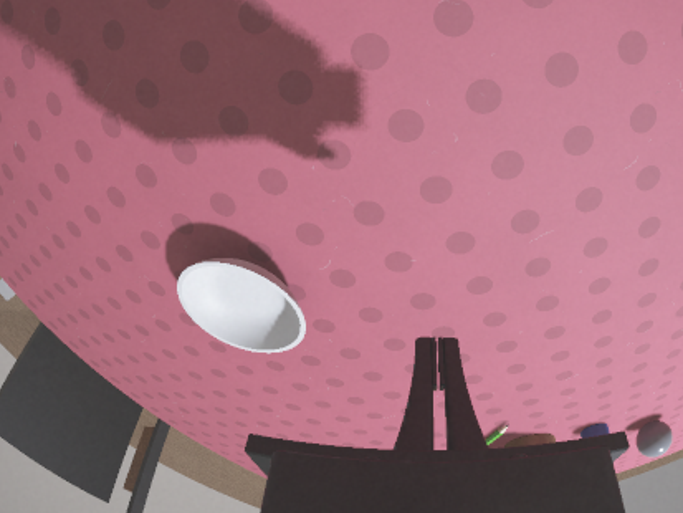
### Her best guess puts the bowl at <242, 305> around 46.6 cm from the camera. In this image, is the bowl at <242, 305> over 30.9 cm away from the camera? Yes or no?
no

